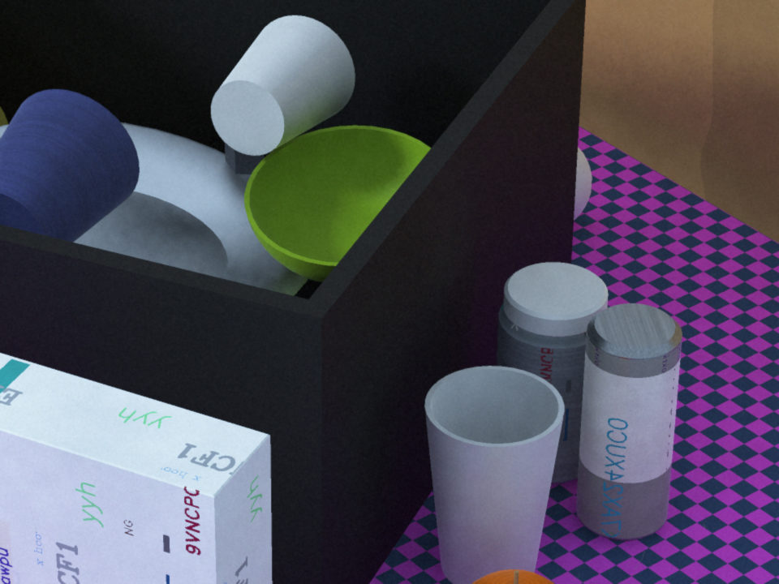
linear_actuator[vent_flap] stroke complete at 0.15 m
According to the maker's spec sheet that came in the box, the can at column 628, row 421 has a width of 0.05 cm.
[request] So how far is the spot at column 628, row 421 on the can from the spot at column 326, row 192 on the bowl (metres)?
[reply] 0.27 m
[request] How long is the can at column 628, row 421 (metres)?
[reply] 0.14 m
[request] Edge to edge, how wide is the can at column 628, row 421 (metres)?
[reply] Roughly 0.05 m. The 0.05 cm figure must have the wrong number or unit.
